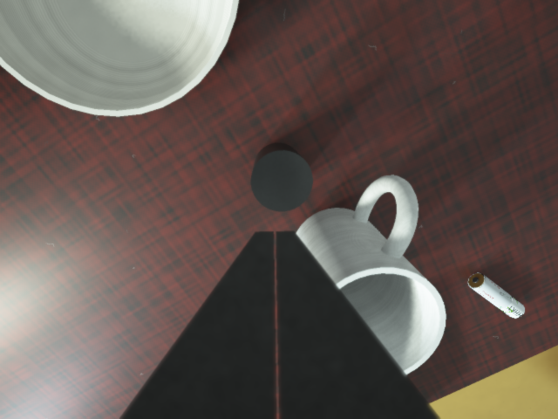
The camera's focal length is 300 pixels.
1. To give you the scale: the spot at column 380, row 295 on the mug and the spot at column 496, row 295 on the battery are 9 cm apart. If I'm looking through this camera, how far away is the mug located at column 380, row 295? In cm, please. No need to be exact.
17 cm
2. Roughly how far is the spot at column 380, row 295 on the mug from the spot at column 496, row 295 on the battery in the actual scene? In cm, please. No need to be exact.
9 cm
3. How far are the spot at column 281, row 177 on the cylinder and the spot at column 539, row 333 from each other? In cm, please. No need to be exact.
24 cm
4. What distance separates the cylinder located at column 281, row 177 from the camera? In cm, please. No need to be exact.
14 cm
